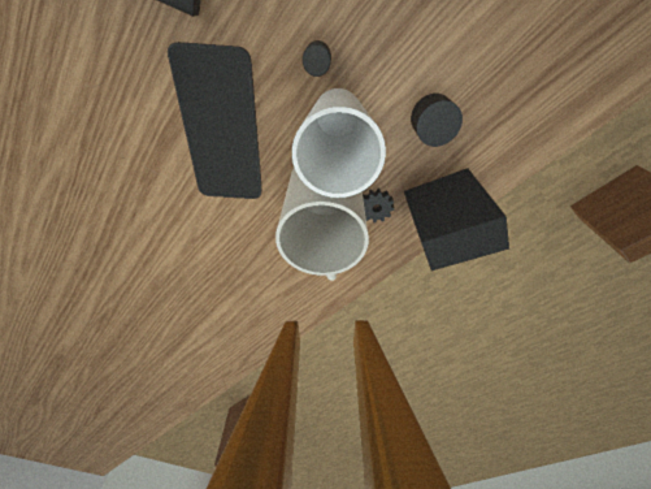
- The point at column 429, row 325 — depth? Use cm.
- The point at column 429, row 325 is at a depth of 192.1 cm.
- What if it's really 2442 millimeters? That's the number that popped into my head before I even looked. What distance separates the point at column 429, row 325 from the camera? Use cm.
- The camera sees the point at column 429, row 325 at a depth of 192.1 cm.
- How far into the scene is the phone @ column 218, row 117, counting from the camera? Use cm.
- The camera is separated from the phone @ column 218, row 117 by 29.2 cm.
